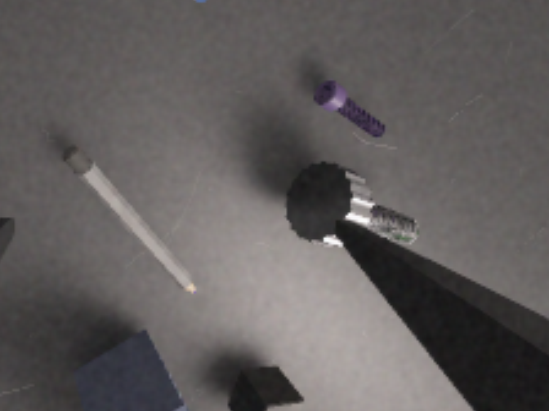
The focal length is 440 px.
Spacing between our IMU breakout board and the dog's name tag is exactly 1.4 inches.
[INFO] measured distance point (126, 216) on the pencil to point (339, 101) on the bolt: 5 inches
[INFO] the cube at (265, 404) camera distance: 13 inches
